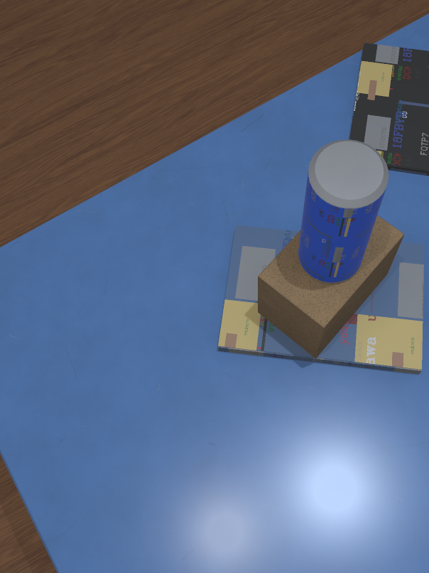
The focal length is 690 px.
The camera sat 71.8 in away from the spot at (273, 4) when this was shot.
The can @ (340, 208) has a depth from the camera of 16.7 in.
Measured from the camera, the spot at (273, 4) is 71.8 in away.
